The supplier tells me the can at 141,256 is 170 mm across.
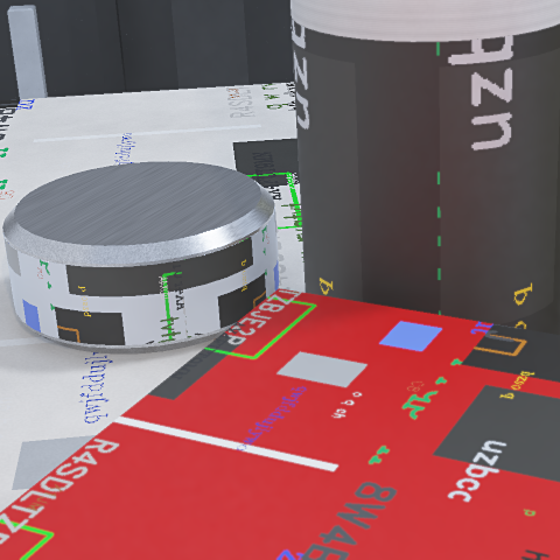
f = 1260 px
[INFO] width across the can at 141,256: 170 mm
